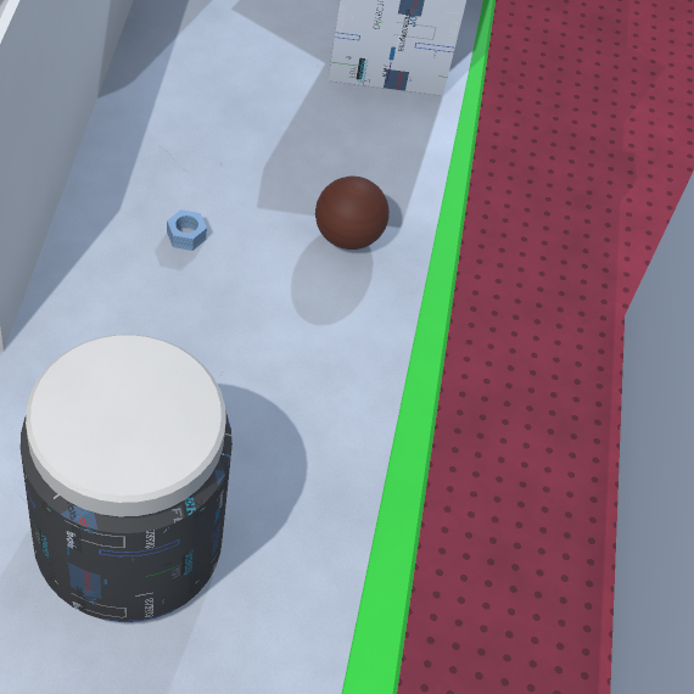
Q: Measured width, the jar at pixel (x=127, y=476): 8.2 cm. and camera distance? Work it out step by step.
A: Physical size ≈ 8.2 cm (given)
Opposite edges: (24, 478), (228, 478)
Apparent size = 228 − 24 = 204 px
Focal length ≈ 1320 px
Distance from the camera = focal length × physical size / apparent size = 1320 × 8.2 / 204 = 53.1 cm
